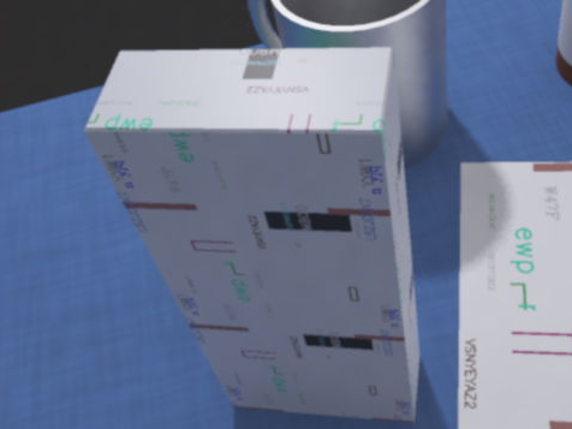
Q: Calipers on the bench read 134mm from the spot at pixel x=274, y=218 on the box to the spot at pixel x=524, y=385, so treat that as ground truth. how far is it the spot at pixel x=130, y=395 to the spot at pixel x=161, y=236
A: I get 116mm.
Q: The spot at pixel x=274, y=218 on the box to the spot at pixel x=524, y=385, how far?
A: Straight line: 134mm.
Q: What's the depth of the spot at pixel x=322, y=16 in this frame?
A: The camera is 348mm from the spot at pixel x=322, y=16.
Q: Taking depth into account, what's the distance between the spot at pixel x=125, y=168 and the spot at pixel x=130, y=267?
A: Straight line: 159mm.
